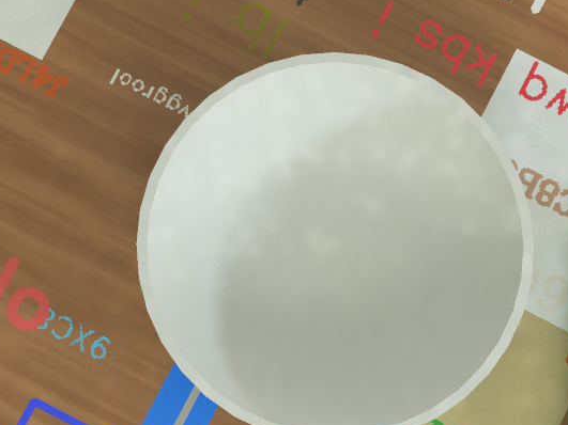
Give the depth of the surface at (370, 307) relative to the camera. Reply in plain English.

Seen from the camera, the surface at (370, 307) lies at a depth of 75.2 centimetres.

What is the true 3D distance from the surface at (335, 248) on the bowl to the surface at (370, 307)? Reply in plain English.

Straight-line distance, the surface at (335, 248) on the bowl to the surface at (370, 307): 2.1 centimetres.

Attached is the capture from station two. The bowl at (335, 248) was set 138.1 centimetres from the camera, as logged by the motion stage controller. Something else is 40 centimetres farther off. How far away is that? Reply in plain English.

That comes to 178.1 centimetres.

